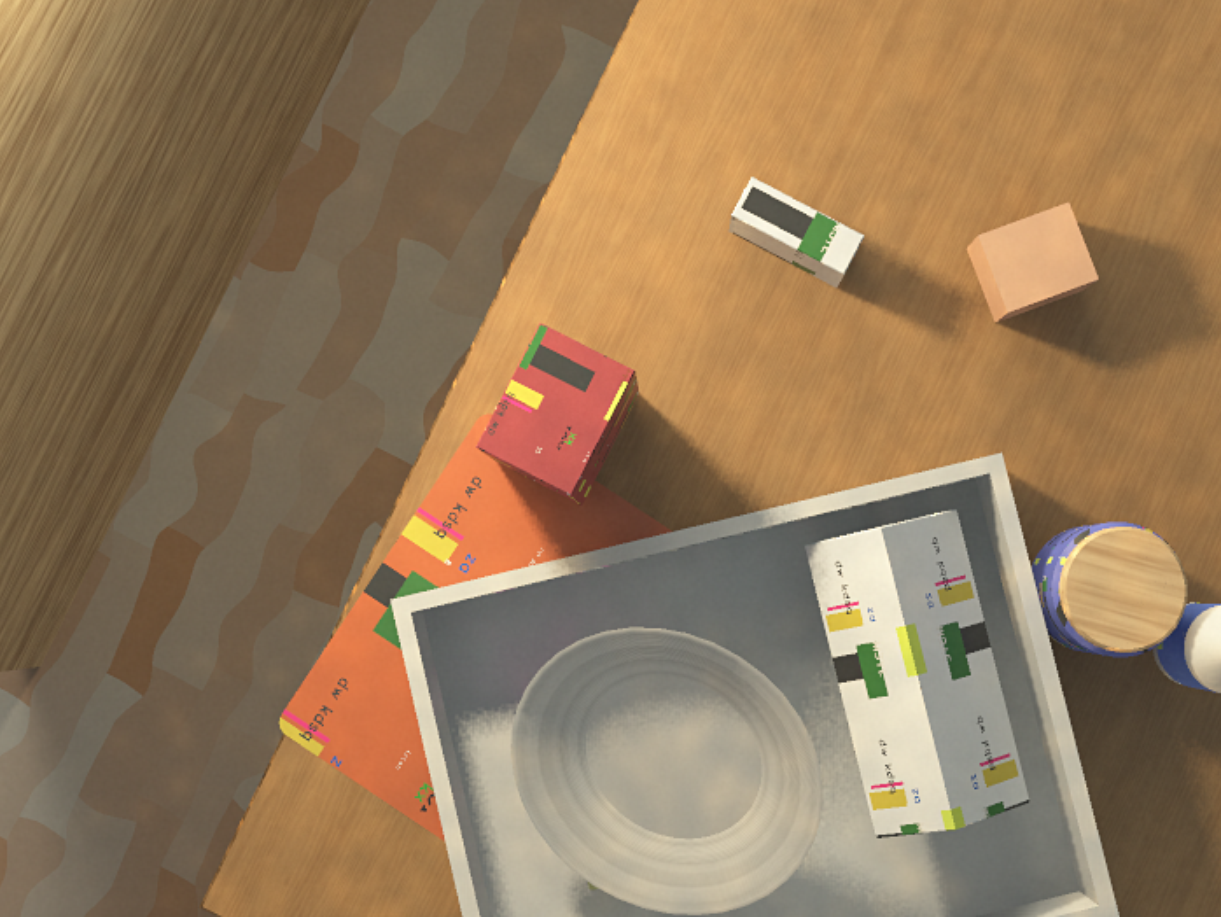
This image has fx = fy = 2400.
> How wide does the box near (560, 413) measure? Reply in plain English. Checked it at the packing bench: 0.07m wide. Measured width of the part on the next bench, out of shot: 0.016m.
0.07m
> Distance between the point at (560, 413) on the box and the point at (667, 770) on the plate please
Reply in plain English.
It comes to 0.24m.
